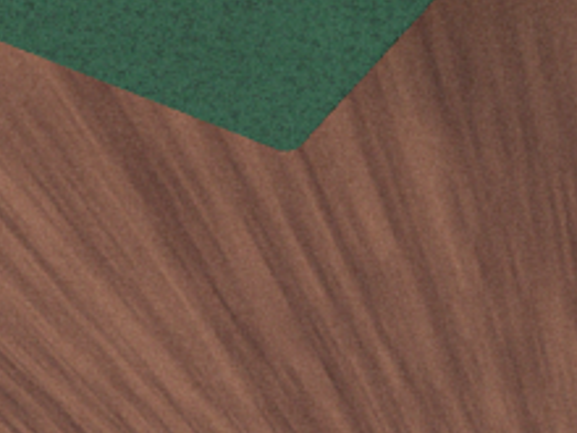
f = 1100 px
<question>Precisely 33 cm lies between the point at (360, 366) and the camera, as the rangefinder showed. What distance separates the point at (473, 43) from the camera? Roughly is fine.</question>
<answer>Depth: 22 cm.</answer>
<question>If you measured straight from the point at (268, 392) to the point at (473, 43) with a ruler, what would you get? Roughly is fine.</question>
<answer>It comes to 16 cm.</answer>
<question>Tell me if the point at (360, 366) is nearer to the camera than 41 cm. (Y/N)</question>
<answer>Y.</answer>
